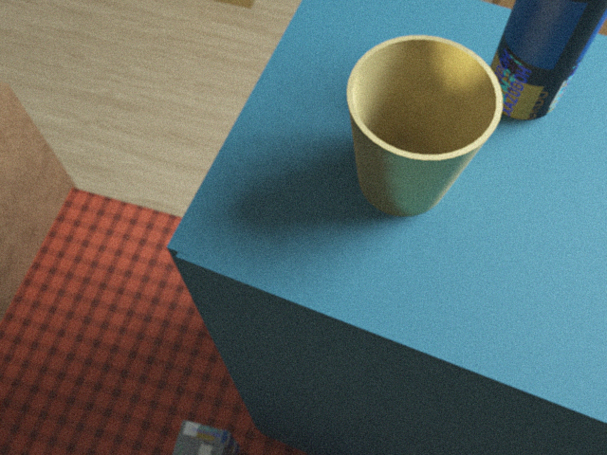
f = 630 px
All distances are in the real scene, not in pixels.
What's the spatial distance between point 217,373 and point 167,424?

12.3 centimeters

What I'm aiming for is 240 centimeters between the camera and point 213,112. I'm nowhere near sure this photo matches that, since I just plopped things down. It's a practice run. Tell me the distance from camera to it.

252.6 centimeters

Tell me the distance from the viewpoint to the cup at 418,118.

41.4 centimeters

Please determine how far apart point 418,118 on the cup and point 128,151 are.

218.2 centimeters

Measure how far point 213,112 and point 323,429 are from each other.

191.7 centimeters

